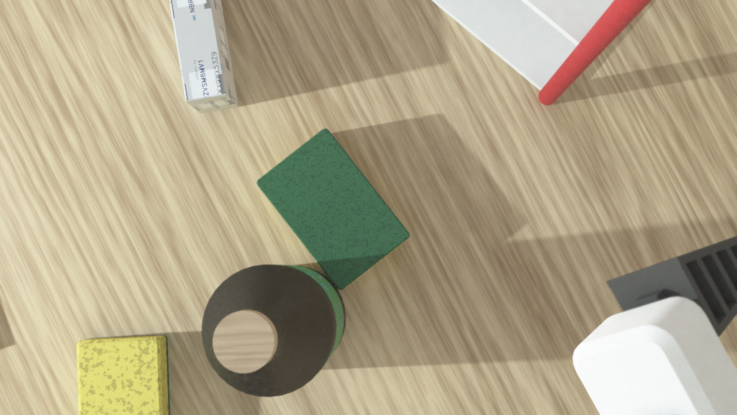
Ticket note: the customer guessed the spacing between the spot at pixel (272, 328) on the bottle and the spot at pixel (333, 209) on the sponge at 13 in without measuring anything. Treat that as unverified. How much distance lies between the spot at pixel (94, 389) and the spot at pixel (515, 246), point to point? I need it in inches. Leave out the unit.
12.3
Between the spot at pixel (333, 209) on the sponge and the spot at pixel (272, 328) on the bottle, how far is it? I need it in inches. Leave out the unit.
10.6
